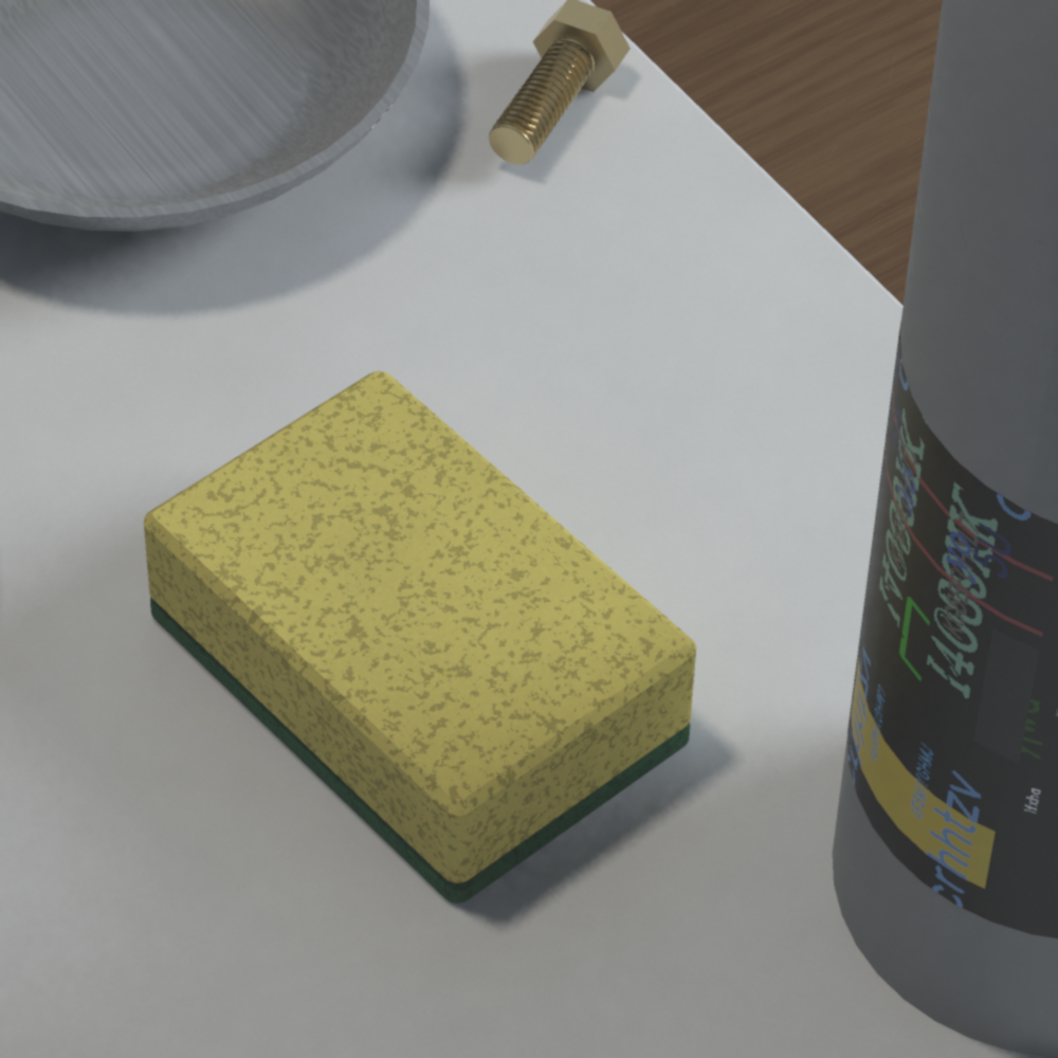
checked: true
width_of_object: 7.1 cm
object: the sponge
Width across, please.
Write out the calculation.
Real size = 7.1 cm (your figure)
Answer: 7.1 cm
